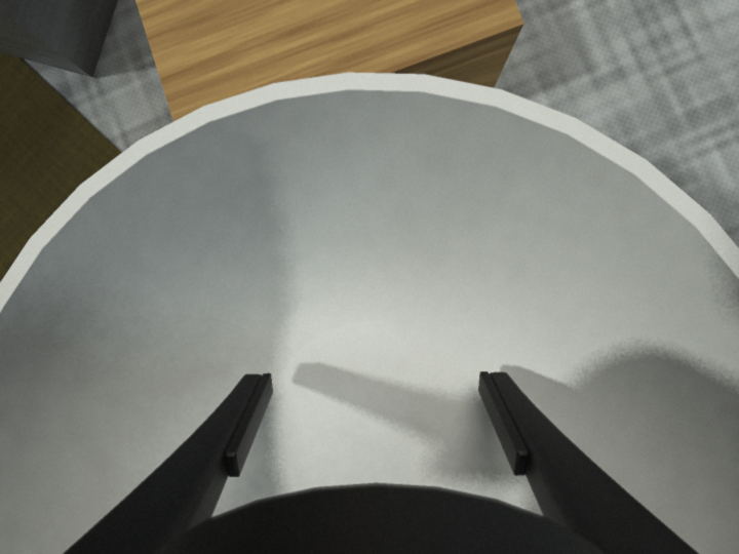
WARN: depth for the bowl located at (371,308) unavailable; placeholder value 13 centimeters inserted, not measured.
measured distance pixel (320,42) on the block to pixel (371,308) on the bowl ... 6.5 centimeters
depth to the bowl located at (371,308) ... 10.9 centimeters
